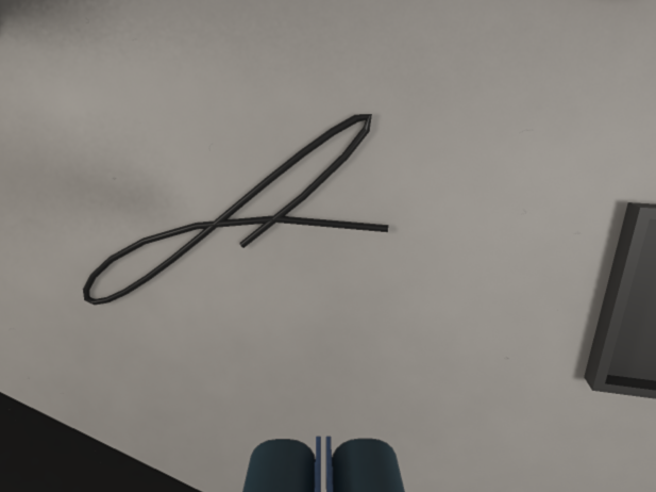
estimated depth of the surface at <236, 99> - 26 centimetres
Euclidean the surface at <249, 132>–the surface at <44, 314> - 22 centimetres
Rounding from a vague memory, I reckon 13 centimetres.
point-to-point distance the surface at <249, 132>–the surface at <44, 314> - 22 centimetres
